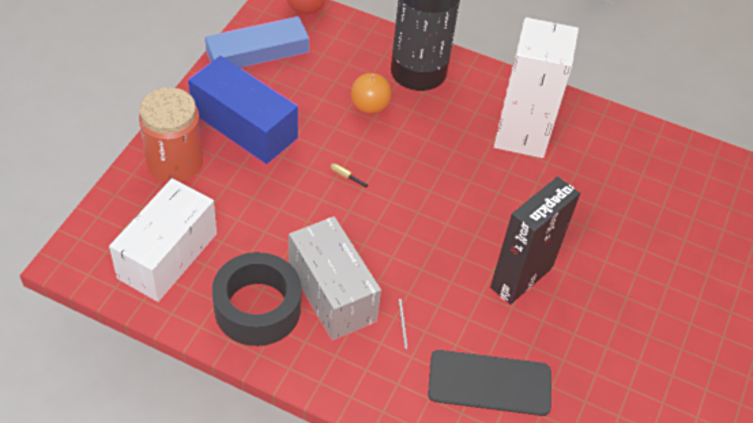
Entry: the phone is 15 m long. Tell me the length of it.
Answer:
It looks closer to 15cm, so I'd double-check that 15 m.
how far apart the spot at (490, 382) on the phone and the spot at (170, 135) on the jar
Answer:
53cm
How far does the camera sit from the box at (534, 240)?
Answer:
123cm
